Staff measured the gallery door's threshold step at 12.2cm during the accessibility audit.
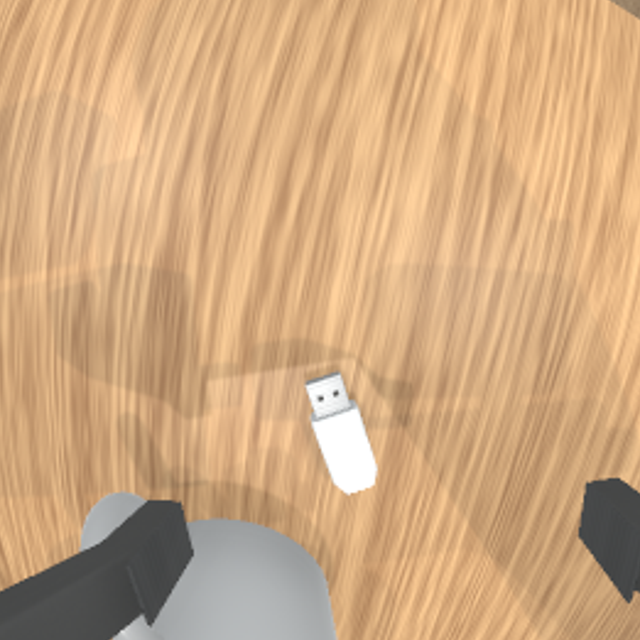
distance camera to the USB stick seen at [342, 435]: 14.4cm
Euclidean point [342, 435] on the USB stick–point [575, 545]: 14cm
